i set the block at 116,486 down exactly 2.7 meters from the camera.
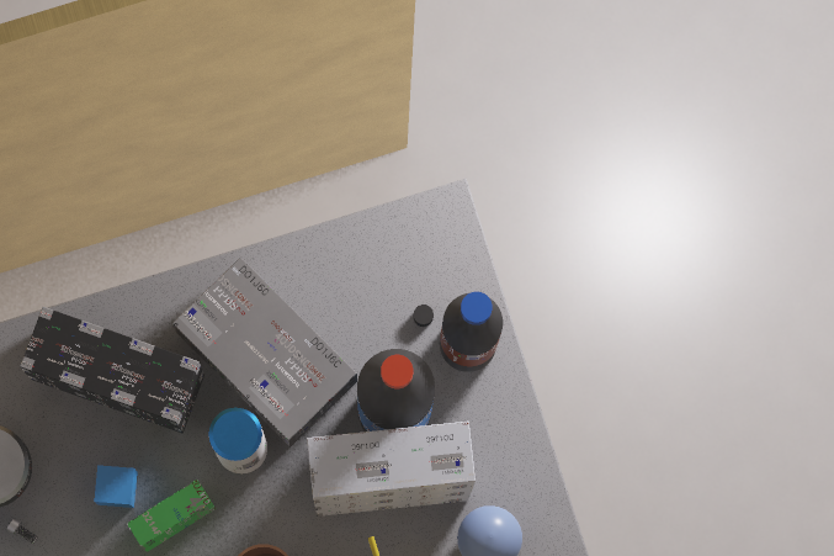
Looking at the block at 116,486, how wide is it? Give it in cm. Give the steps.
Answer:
Depth ≈ 270.0 cm (as stated)
Opposite edges: (97, 484), (135, 488)
Size in the image = √((135 − 97)² + (488 − 484)²) = 38 px
Focal length ≈ 2630 px
Physical size = depth × size in the image / focal length = 270.0 × 38 / 2630 = 3.9 cm
